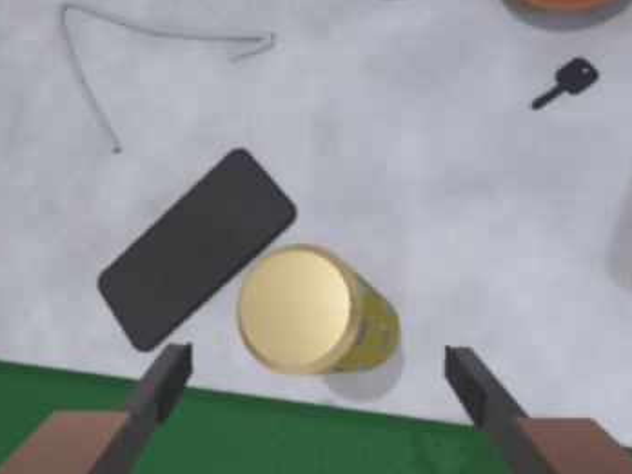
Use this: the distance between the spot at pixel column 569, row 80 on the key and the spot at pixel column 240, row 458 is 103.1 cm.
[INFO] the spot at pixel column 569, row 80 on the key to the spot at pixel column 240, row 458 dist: 103.1 cm
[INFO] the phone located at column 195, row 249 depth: 39 cm
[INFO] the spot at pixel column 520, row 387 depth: 31.3 cm
